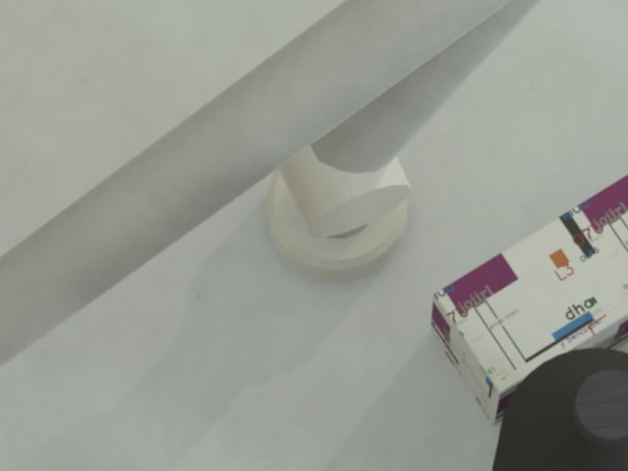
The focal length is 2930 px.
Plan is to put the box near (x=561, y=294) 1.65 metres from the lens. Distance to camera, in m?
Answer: 1.49
